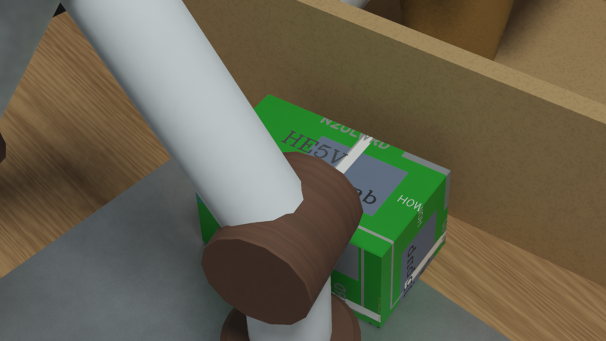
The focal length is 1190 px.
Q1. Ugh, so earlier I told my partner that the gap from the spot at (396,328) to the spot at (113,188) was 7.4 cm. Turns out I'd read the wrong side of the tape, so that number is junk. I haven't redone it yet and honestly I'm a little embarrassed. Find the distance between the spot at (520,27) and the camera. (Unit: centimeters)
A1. ~85.8 cm

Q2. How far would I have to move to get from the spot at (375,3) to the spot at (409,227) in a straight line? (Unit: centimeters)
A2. ~28.1 cm

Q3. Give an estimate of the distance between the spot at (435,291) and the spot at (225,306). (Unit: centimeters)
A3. ~12.3 cm

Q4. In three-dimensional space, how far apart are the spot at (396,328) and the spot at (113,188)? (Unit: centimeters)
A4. ~21 cm

